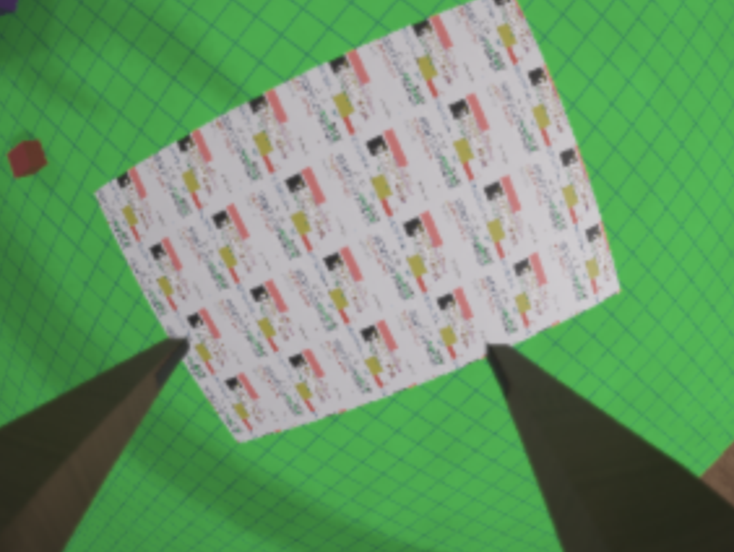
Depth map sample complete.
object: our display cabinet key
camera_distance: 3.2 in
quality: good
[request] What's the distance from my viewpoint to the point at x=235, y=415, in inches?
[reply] 12.2
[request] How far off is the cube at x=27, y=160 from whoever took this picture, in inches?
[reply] 9.2
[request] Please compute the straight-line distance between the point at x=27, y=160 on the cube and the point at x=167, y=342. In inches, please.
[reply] 9.1
